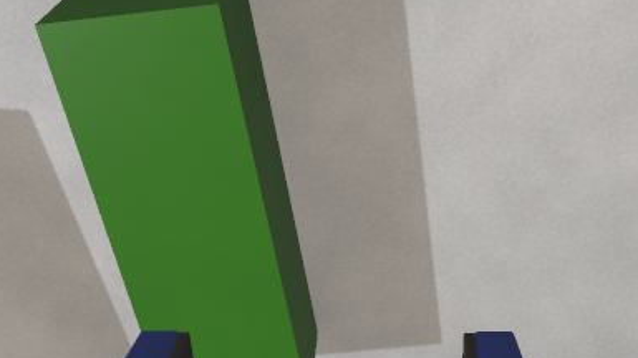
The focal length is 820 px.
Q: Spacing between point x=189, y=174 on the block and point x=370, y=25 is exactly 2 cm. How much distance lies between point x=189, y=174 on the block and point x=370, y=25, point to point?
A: 2 cm
